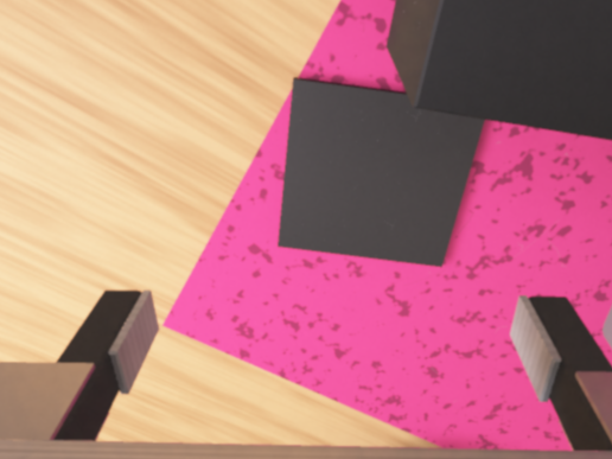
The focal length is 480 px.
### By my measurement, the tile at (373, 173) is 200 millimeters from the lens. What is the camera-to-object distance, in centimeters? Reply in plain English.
The z-distance from the camera to the tile at (373, 173) is 20 cm.

